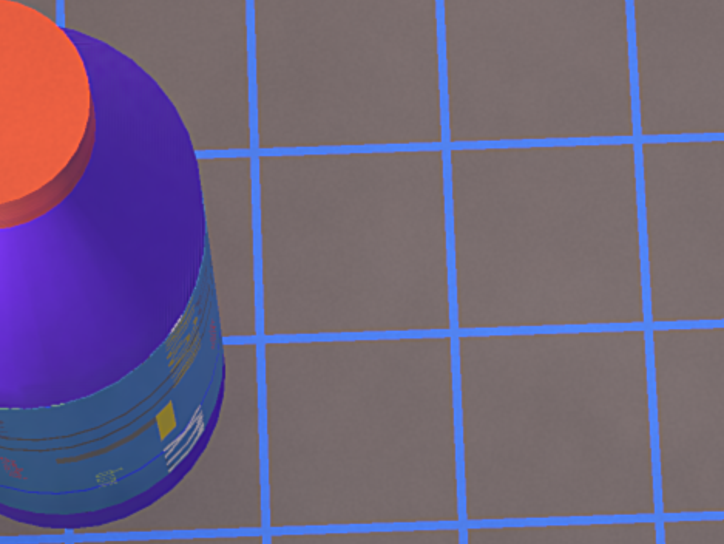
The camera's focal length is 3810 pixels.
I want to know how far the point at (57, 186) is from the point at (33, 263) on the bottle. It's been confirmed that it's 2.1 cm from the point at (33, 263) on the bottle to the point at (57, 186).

2.1 cm

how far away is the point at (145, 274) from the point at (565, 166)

14 cm

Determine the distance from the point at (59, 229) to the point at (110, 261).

1.3 cm

